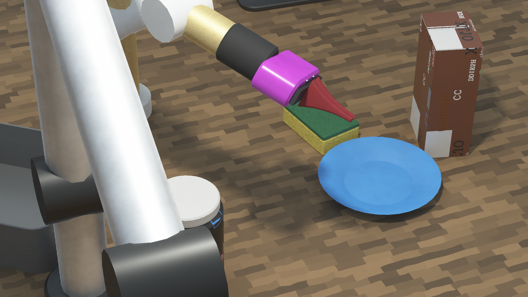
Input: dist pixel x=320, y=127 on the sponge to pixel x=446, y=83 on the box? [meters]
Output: My estimate is 0.19 metres.
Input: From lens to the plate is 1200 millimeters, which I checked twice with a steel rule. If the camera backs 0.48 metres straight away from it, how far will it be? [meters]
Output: Going by the figure you gave, it's 1.68 metres.
